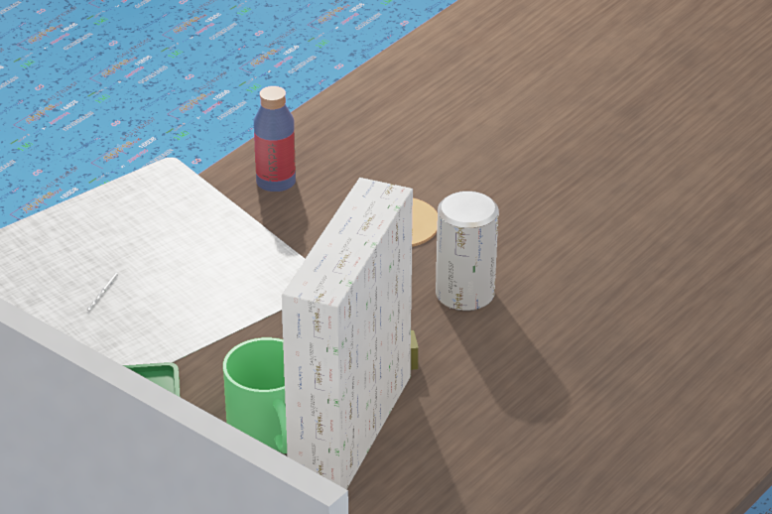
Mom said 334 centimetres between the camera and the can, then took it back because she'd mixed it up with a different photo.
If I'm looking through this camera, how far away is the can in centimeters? About 224 centimetres.
